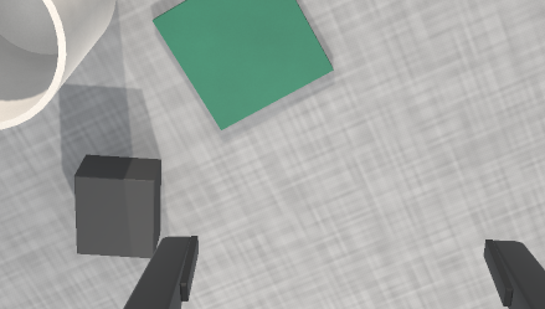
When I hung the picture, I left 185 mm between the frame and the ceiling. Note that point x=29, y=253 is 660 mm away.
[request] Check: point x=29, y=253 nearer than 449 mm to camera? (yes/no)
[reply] No.
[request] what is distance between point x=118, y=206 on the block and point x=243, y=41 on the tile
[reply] Approximately 154 mm.
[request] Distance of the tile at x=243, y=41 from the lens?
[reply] Approximately 585 mm.
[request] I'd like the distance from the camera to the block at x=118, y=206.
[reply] Approximately 596 mm.
